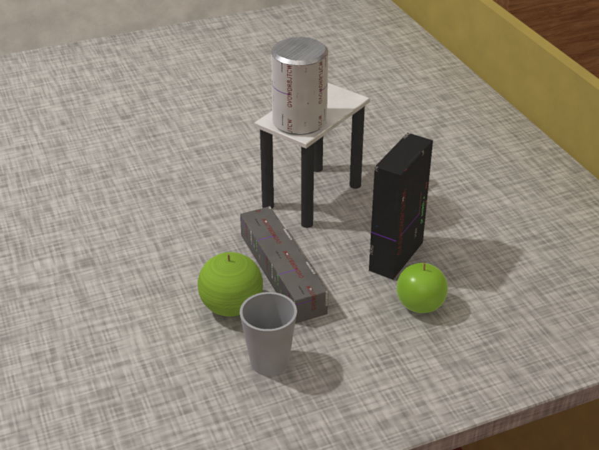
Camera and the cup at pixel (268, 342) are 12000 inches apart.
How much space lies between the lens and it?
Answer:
It looks closer to 42.9 inches, so I'd double-check that 12000 inches.
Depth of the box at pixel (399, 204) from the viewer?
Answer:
47 inches
